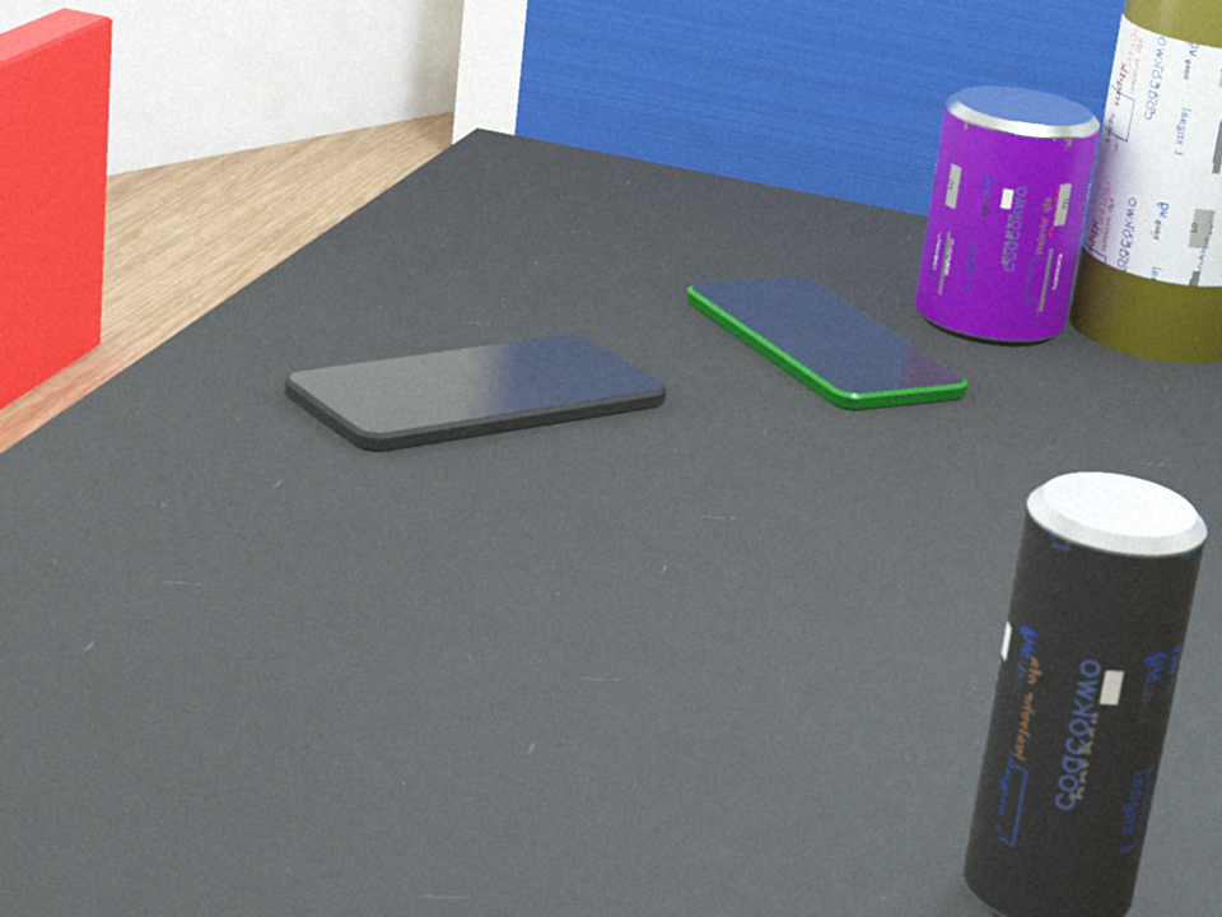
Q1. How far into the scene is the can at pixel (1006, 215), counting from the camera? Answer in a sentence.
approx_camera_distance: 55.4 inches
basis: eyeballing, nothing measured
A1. I'd say 51.8 inches.

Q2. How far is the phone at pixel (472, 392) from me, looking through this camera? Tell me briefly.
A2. Maybe 46.3 inches.

